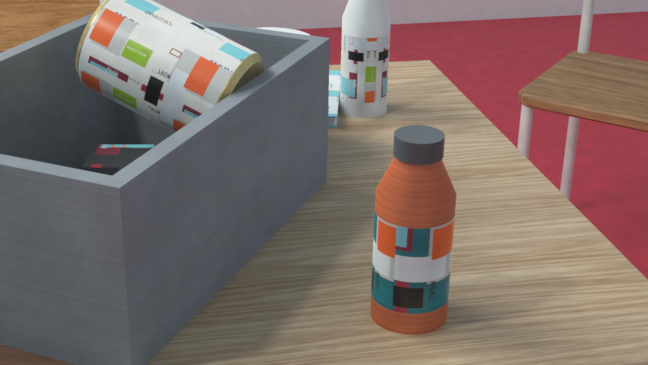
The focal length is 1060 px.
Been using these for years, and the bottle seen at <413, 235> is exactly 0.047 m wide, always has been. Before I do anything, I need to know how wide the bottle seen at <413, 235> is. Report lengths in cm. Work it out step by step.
Real size = 4.7 cm (given)
Answer: 4.7 cm
